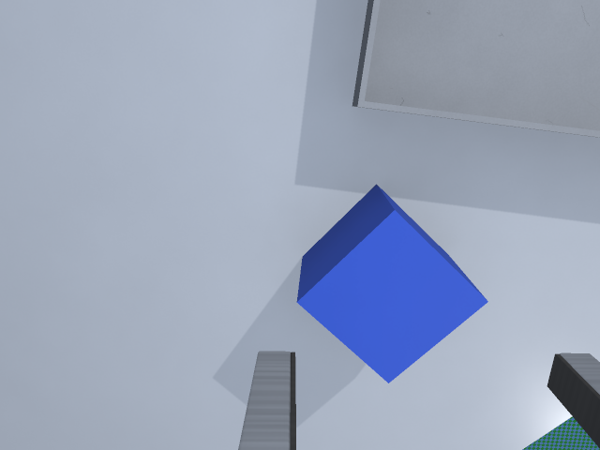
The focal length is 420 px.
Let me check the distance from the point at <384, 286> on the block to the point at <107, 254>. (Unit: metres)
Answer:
0.129 m
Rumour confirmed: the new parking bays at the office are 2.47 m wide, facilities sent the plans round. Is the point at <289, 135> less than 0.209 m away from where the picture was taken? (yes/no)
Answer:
yes
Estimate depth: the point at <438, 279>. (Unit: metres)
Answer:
0.141 m
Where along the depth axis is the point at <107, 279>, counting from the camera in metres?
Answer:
0.198 m
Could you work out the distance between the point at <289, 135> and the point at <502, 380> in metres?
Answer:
0.154 m
